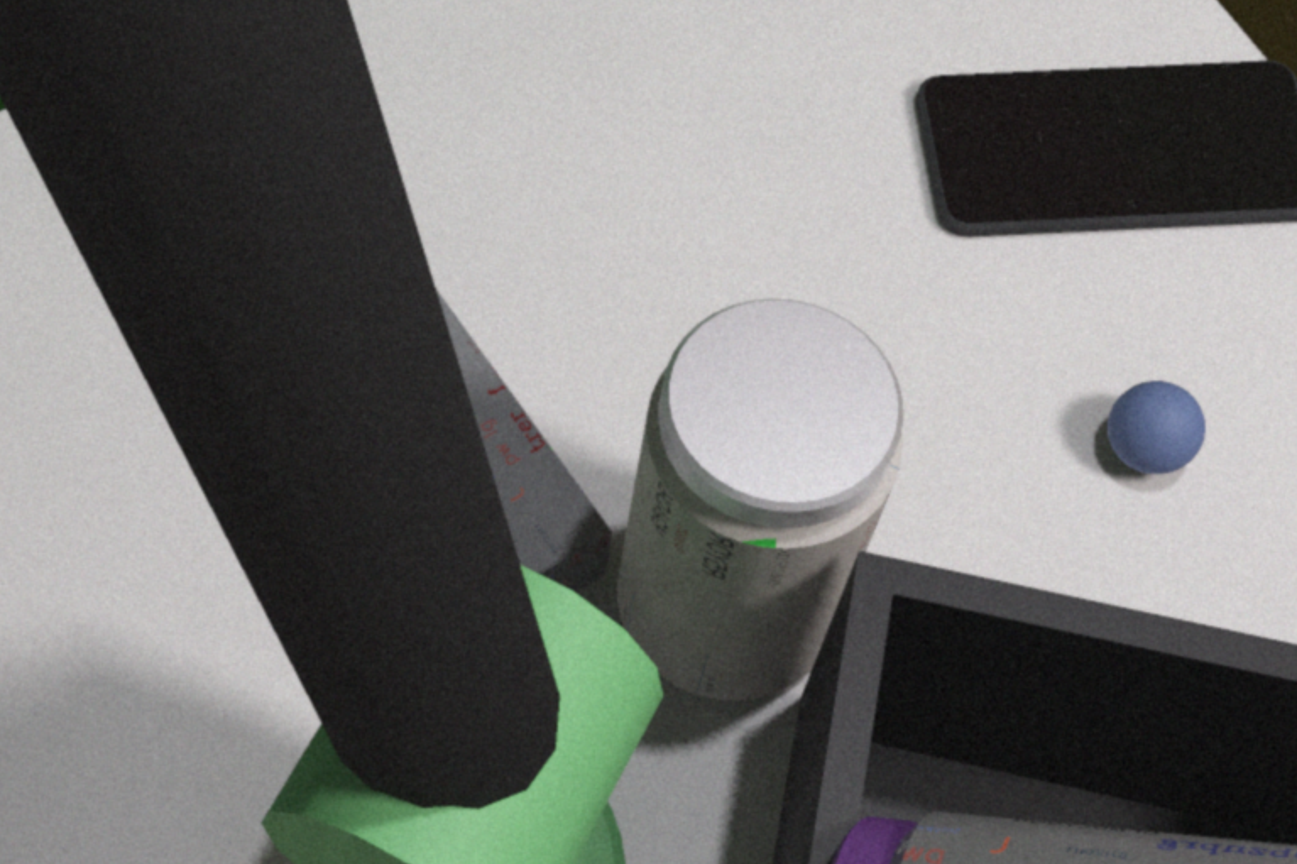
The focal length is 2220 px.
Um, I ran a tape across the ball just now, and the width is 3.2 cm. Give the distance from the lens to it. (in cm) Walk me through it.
Actual size = 3.2 cm, as given
Endpoints: (1108, 426), (1204, 426)
Apparent size = 1204 − 1108 = 96 px
Depth = focal length × actual size ÷ apparent size = 2220 × 3.2 ÷ 96 = 74.0 cm
